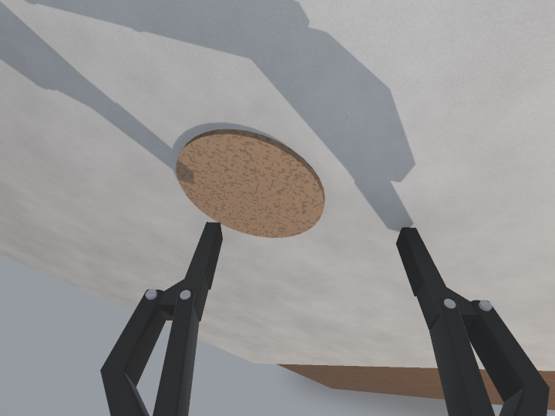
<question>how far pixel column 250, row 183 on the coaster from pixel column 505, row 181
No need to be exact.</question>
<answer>0.12 metres.</answer>
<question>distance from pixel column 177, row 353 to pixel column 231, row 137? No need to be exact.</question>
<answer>0.1 metres.</answer>
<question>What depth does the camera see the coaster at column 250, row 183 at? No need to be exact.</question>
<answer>0.17 metres.</answer>
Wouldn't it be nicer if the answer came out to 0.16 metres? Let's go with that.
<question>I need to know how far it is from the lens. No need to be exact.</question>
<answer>0.17 metres.</answer>
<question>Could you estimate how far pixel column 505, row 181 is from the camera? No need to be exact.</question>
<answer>0.13 metres.</answer>
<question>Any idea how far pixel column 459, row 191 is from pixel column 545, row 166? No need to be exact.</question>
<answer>0.03 metres.</answer>
